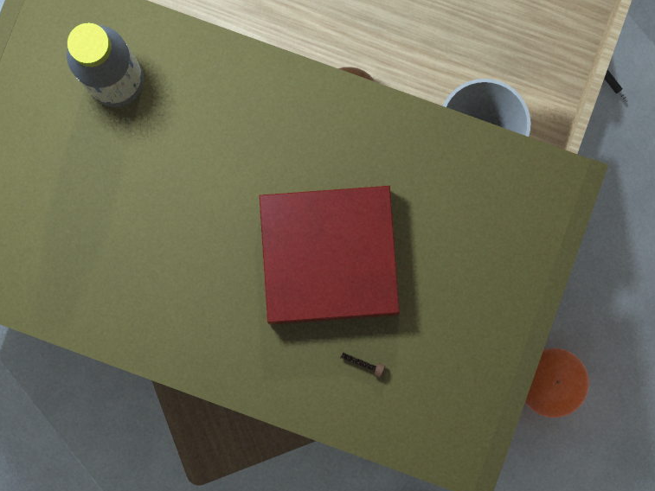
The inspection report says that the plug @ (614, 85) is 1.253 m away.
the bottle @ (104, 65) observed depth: 0.869 m
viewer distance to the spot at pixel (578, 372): 1.19 m
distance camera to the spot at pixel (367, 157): 0.939 m
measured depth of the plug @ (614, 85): 1.253 m
